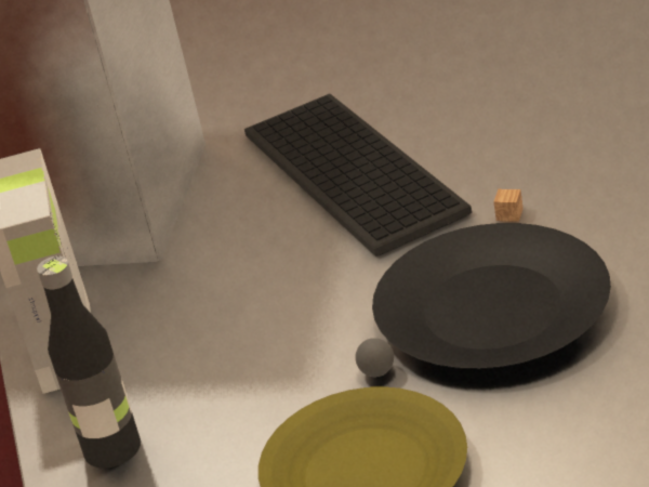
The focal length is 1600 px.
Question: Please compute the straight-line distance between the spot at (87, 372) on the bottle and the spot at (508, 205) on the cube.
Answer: Roughly 0.55 metres in a straight line.

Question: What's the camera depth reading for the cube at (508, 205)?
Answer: 1.83 metres or so.

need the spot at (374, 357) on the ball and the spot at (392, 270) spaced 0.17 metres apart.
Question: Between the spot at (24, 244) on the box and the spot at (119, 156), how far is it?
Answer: They're about 0.23 metres apart.

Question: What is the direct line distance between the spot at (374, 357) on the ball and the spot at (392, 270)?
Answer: roughly 0.16 metres

